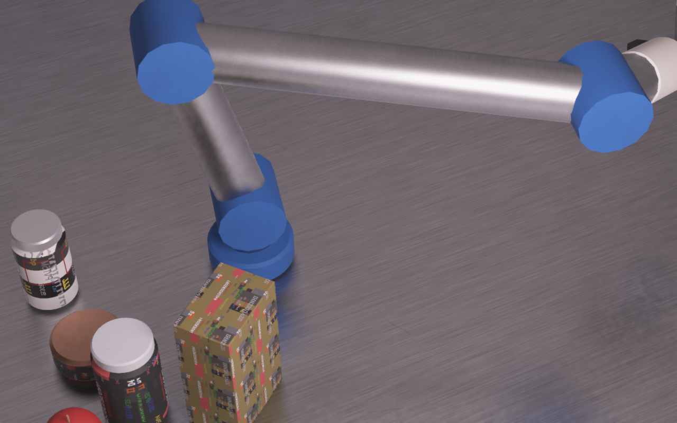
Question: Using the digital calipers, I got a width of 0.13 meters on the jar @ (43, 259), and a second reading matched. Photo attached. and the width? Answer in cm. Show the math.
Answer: Physical size ≈ 13.0 cm (your figure)
So the width is 13.0 cm.
